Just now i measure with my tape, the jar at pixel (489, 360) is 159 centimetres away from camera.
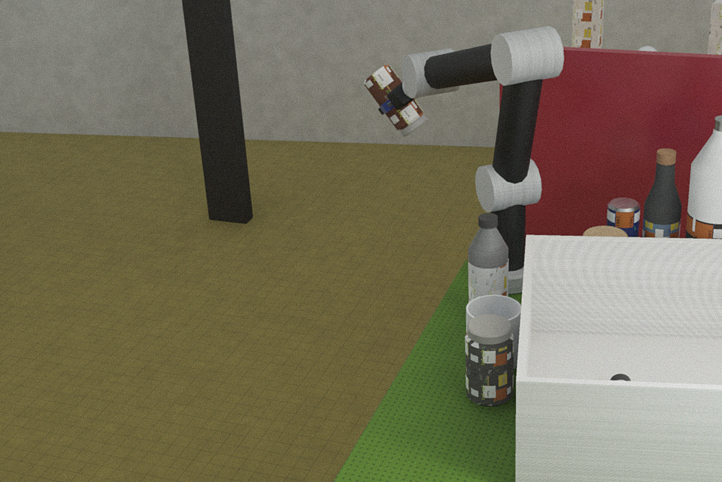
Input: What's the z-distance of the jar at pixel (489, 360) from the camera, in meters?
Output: 1.59 metres.
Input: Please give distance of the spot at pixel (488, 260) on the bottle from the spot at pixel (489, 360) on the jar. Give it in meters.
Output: 0.22 metres.
